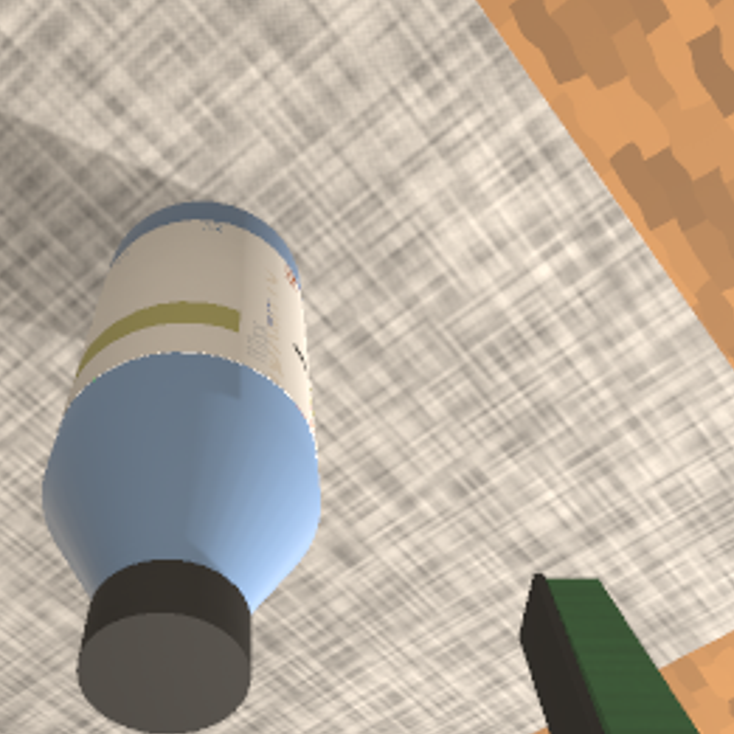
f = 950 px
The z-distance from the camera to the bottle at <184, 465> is 17.7 centimeters.
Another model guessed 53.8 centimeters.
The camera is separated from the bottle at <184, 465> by 17.7 centimeters.
